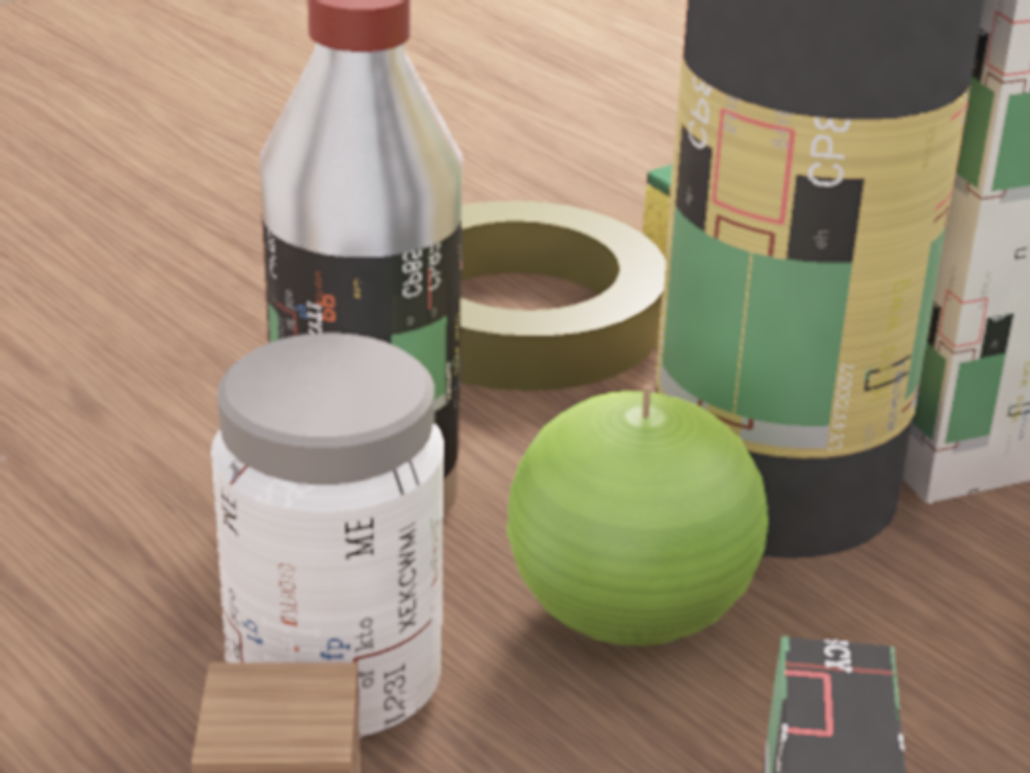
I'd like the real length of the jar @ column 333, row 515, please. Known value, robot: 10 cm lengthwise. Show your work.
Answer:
Real span ≈ 10.0 cm (from the question)
Answer: 10.0 cm
